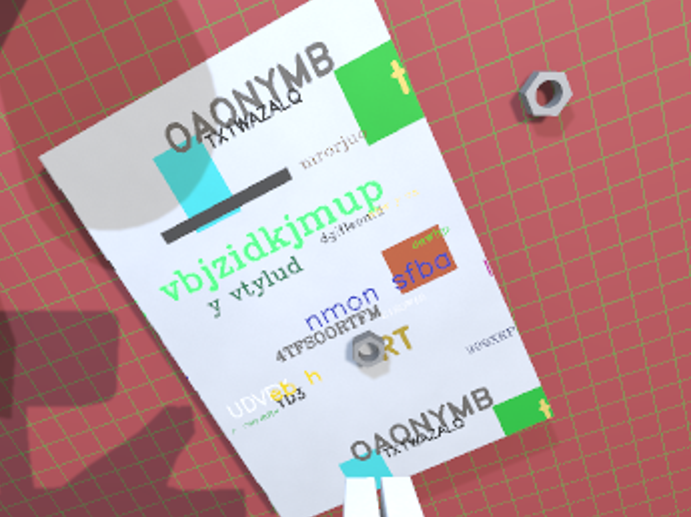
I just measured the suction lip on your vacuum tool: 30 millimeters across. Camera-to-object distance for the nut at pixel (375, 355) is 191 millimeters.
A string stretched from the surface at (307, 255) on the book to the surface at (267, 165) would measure 28 millimeters.
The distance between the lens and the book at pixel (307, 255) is 183 millimeters.
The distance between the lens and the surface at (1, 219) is 191 millimeters.
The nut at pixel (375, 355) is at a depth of 191 millimeters.
